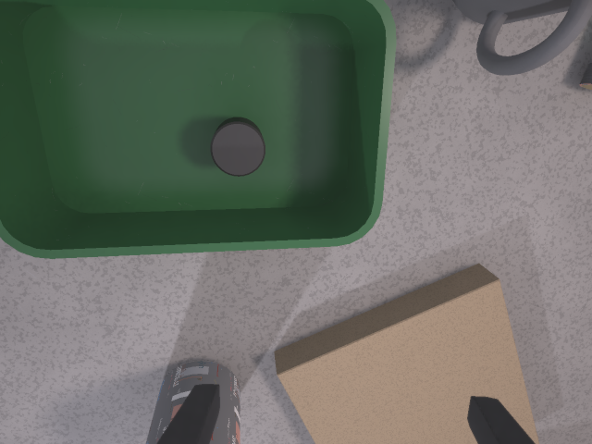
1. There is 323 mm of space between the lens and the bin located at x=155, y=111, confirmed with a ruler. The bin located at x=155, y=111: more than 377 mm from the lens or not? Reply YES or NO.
NO
